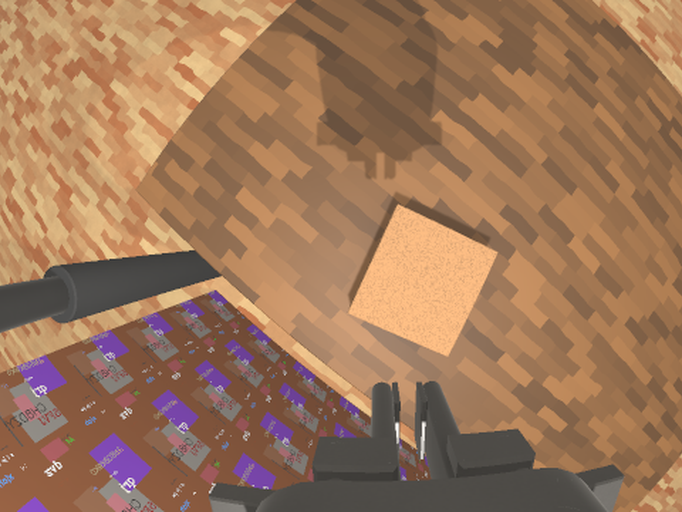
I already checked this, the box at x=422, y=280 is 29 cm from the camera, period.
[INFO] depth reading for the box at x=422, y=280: 29 cm
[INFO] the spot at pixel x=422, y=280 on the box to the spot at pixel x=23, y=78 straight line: 165 cm
